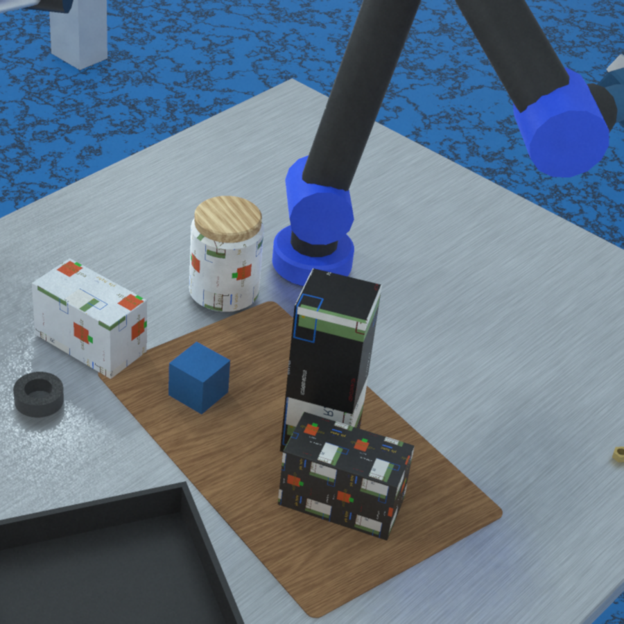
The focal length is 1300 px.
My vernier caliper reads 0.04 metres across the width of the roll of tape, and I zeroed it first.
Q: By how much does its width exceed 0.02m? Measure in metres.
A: It works out to 0.02m.
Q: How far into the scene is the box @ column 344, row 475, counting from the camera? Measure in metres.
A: 0.95m.
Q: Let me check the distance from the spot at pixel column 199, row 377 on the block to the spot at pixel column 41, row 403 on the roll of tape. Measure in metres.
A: It comes to 0.13m.
